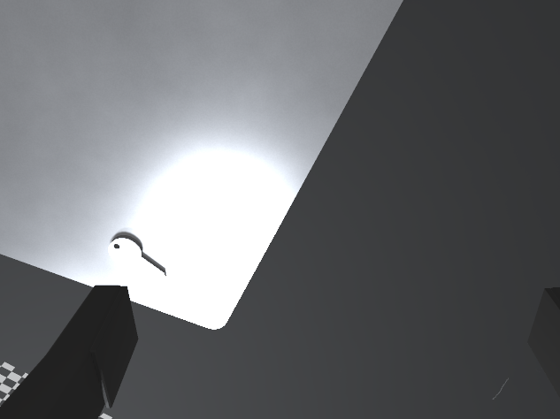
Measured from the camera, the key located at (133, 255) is 12.3 inches away.
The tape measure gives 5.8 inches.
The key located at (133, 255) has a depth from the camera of 5.8 inches.
